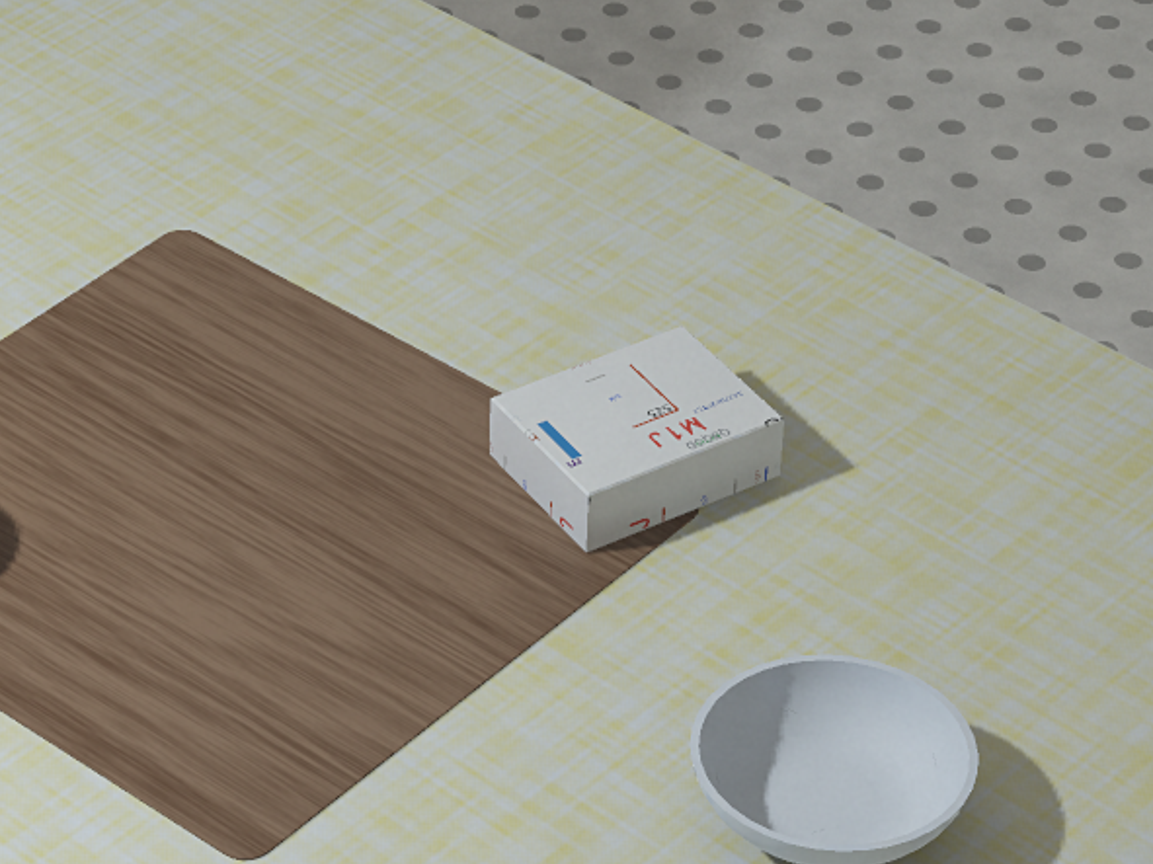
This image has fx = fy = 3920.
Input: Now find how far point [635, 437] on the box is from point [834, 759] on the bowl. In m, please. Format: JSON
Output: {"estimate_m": 0.16}
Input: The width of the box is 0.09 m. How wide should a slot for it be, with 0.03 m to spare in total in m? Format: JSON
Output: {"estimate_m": 0.12}
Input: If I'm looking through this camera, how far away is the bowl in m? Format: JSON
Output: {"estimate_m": 1.3}
